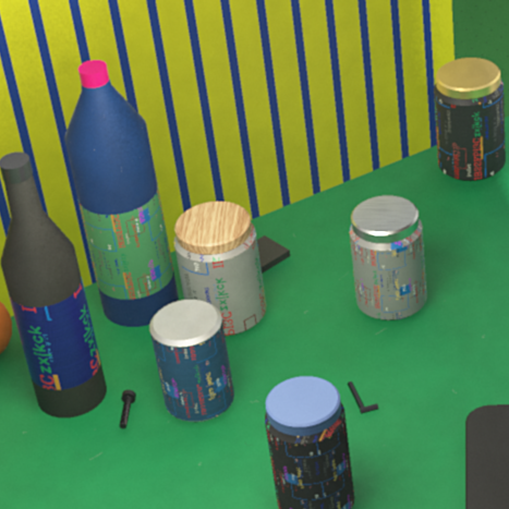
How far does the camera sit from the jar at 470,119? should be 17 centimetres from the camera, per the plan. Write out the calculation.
True size ~ 8.0 cm
Endpoints: (436, 121), (504, 117)
Size in pixels = sqrt((504 - 436)**2 + (121 - 117)**2) = 68 px
Focal length ~ 1570 px
Distance from the camera = focal length * true size / size in pixels = 1570 * 8.0 / 68 = 184.7 cm
